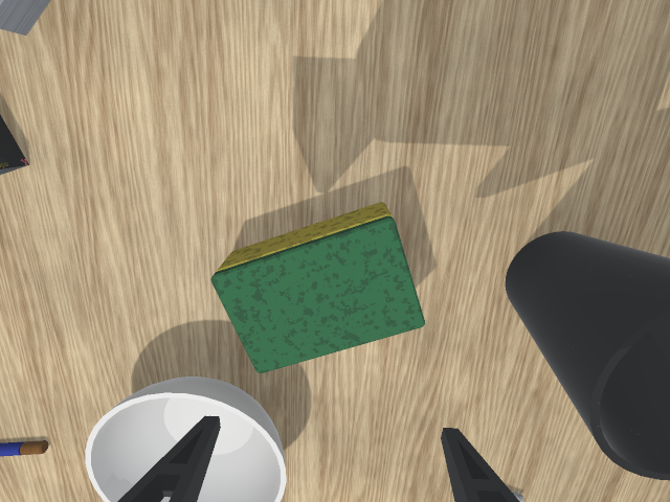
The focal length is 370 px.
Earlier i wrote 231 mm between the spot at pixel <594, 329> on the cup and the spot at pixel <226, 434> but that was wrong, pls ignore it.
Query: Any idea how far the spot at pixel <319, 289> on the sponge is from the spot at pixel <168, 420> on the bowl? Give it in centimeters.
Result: 15.1 cm
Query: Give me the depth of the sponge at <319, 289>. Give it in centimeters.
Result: 17.1 cm
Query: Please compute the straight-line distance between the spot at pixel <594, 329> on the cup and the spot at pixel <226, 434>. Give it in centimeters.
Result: 21.7 cm
